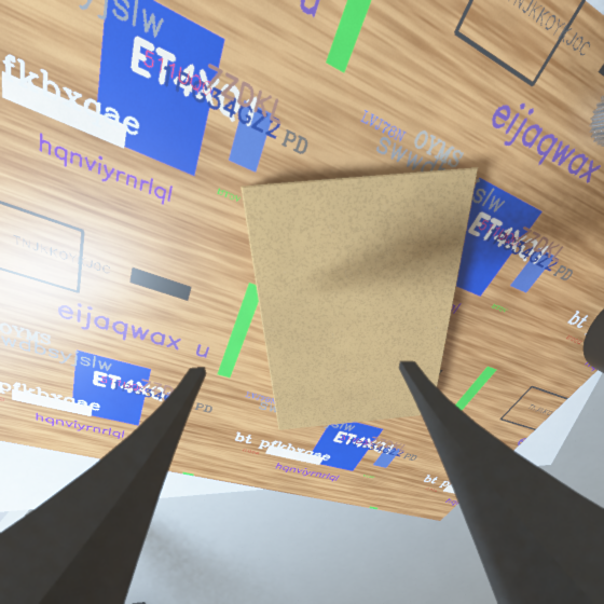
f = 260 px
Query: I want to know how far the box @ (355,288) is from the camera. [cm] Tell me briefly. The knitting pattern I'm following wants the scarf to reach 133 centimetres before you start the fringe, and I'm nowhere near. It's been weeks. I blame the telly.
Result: 15.4 centimetres.
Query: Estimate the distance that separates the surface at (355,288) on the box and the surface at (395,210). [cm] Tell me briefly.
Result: The distance is about 4.7 centimetres.
